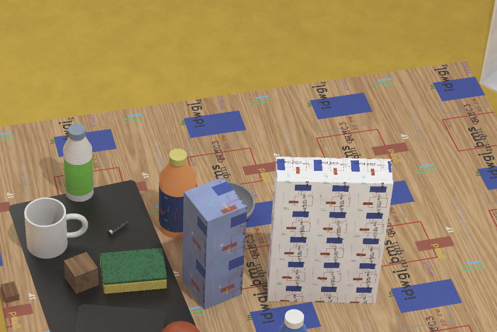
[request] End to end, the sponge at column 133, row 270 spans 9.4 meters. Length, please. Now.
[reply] It looks closer to 0.11 meters, so I'd double-check that 9.4 meters.
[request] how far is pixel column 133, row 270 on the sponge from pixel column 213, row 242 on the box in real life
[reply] 0.19 meters
